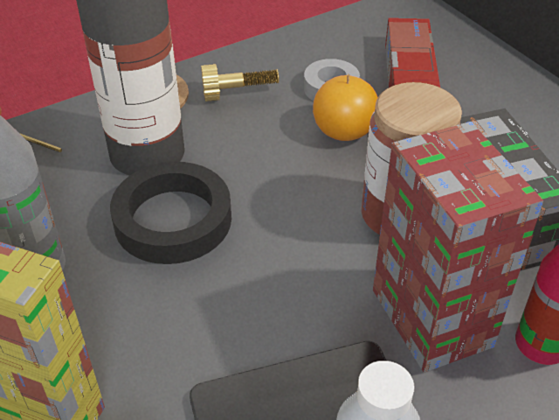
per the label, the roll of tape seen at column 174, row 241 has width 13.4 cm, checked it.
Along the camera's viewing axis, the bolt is 102.8 cm out.
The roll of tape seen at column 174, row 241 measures 13.4 cm across.
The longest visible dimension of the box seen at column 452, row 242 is 23.2 cm.
